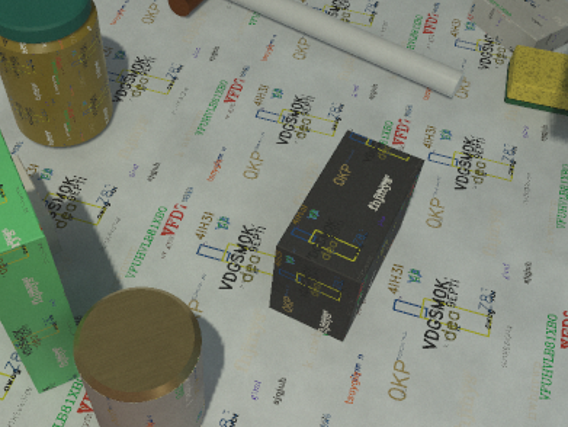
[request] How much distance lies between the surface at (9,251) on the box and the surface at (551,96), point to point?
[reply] Between the surface at (9,251) on the box and the surface at (551,96), the distance is 517mm.
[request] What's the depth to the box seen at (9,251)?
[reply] Relative to the camera, the box seen at (9,251) sits at a depth of 366mm.
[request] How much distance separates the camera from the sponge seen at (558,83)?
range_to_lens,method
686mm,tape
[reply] The camera is separated from the sponge seen at (558,83) by 686mm.
